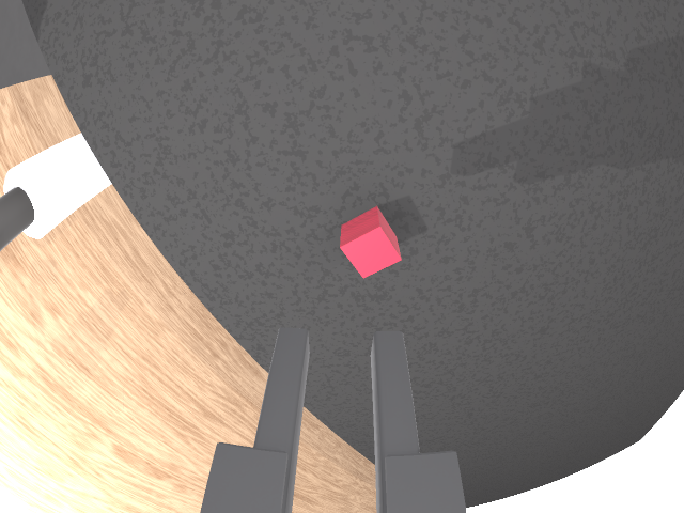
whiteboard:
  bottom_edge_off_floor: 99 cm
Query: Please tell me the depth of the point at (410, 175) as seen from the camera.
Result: 22.3 cm
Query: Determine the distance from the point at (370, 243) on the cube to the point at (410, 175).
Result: 5.9 cm
